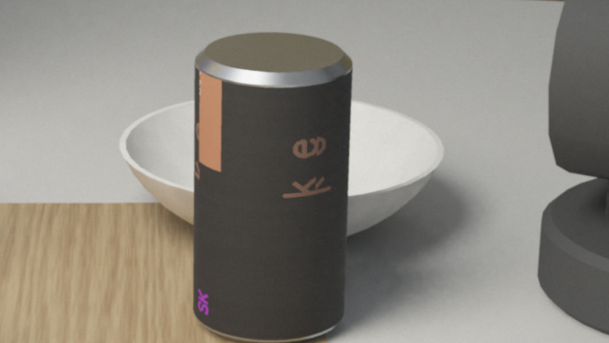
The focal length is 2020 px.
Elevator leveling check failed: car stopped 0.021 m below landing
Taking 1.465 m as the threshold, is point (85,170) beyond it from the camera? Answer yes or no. No
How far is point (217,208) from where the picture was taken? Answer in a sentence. Point (217,208) has a depth from the camera of 0.842 m.
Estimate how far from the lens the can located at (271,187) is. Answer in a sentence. The range from the camera to the can located at (271,187) is 0.83 m.
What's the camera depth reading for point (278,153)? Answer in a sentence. The camera is separated from point (278,153) by 0.825 m.
